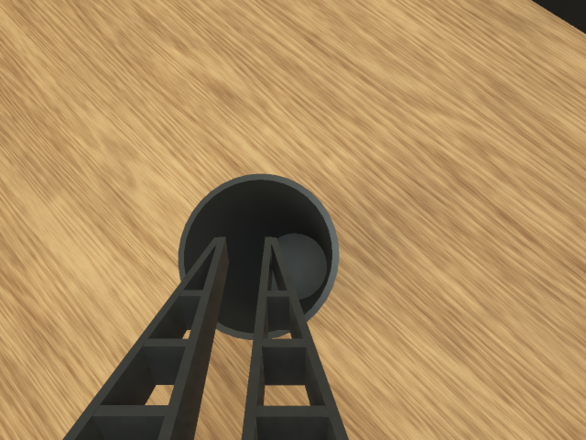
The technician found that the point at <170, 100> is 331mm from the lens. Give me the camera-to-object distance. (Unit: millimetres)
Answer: The point at <170, 100> sits 331mm from the camera.
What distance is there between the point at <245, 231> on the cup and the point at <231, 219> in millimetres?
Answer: A straight line from the point at <245, 231> on the cup to the point at <231, 219> would be 26mm long.
